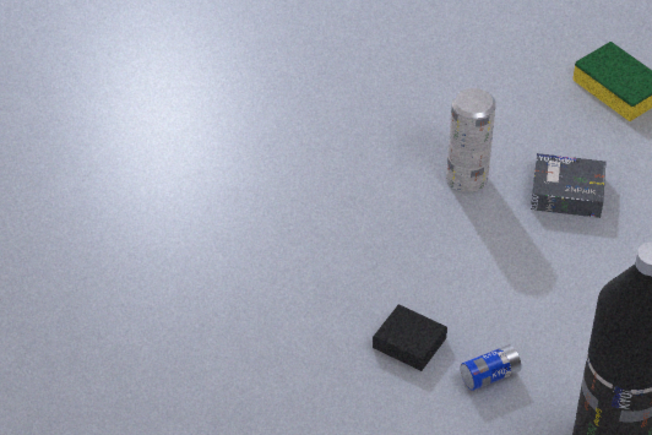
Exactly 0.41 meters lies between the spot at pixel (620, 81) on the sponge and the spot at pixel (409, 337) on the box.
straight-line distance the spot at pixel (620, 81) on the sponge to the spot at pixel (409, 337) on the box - 0.41 meters.
